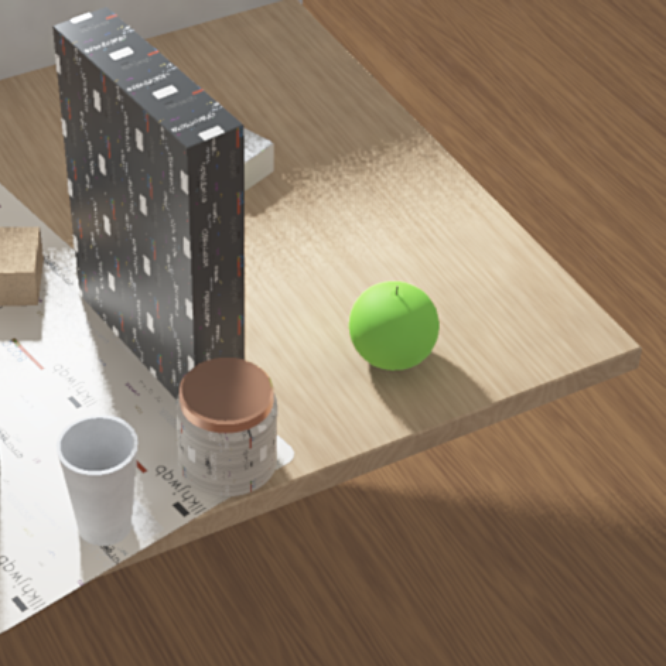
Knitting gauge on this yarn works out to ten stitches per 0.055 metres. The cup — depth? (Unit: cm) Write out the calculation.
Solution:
Real span ≈ 11.3 cm
Endpoints: (96, 415), (96, 545)
Span in the image = 545 − 415 = 130 px
Focal length ≈ 1650 px
Depth = focal length × real span / span in the image = 1650 × 11.3 / 130 = 143.4 cm
